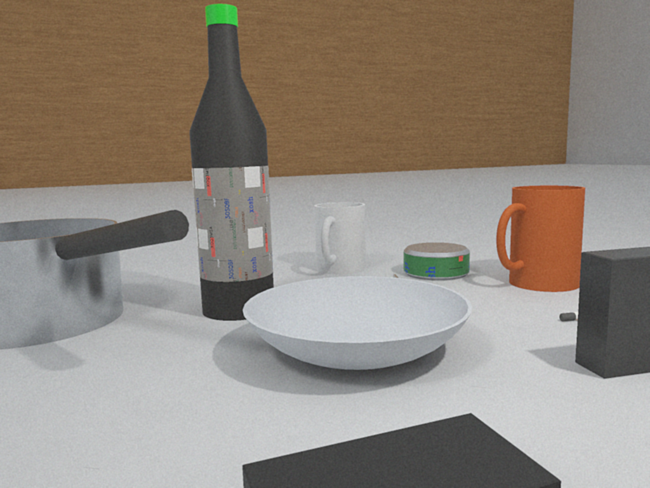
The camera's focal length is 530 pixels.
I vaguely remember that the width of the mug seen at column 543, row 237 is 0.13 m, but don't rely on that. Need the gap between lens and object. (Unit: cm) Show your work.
Physical size ≈ 9.9 cm
Opposite edges: (496, 235), (582, 240)
Size in pixels = √((582 − 496)² + (240 − 235)²) = 86 px
Depth = focal length × physical size ÷ size in pixels = 530 × 9.9 ÷ 86 = 61.0 cm
